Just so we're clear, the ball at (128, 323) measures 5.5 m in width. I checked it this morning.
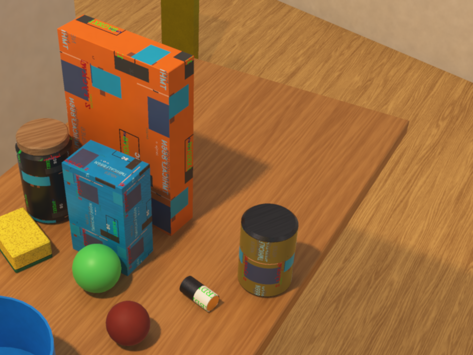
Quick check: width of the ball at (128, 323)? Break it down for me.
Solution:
5.5 m can't be right, so I'll go by the picture.
Depth ≈ 94.2 cm
Edge pixels: (105, 323), (150, 323)
Span in pixels = 150 - 105 = 45 px
Focal length ≈ 760 px
Real span = depth · span in pixels / focal length = 94.2 · 45 / 760 = 5.6 cm
